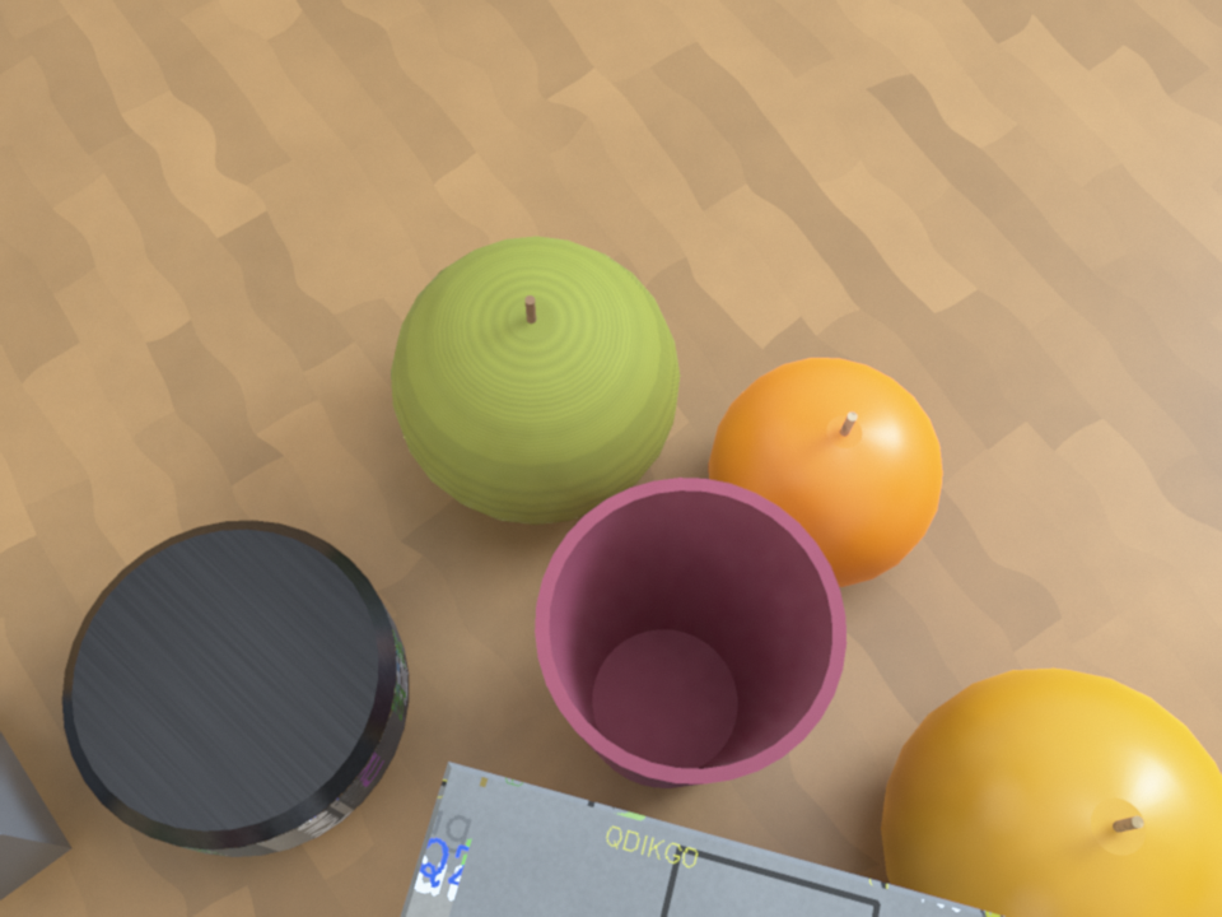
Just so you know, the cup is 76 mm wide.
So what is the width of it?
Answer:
76 mm, going by the figure you gave.
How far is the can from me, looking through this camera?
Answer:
It's 363 mm away.
